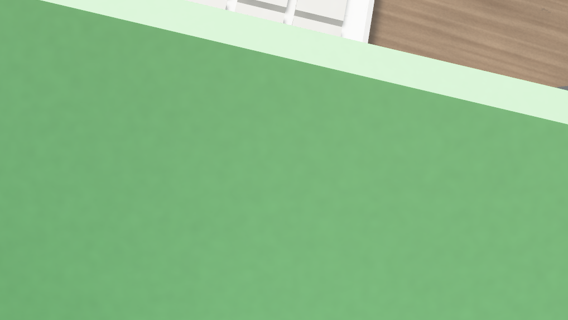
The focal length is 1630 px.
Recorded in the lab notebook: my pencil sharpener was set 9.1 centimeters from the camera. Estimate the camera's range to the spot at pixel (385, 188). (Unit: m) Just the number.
0.235
